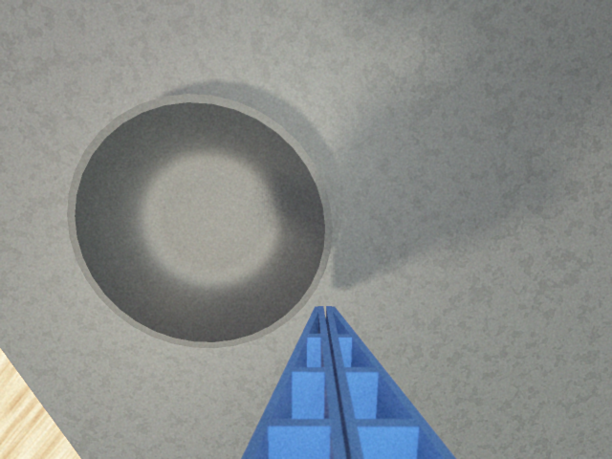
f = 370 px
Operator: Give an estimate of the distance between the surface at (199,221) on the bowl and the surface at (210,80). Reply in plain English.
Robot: A string stretched from the surface at (199,221) on the bowl to the surface at (210,80) would measure 61mm.
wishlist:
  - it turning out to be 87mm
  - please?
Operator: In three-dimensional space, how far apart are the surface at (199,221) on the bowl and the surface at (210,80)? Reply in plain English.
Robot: The 3D distance between the surface at (199,221) on the bowl and the surface at (210,80) comes to 61mm.
